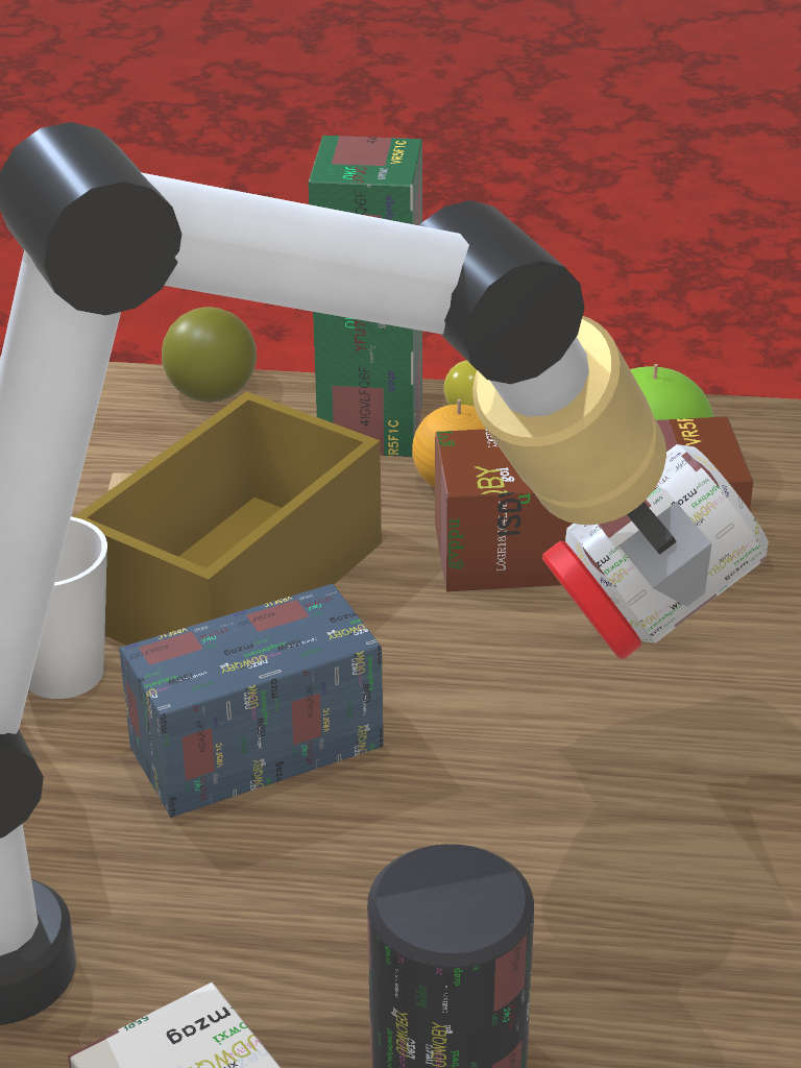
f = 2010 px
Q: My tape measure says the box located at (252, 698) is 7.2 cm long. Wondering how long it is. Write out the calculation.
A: Physical size = 7.2 cm (as stated)
No estimate is needed, so the answer is 7.2 cm.
